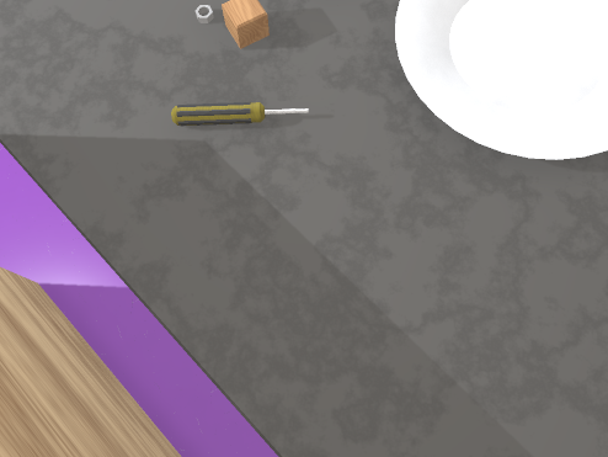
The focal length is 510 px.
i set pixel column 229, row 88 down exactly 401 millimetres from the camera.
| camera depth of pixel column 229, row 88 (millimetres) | 401 |
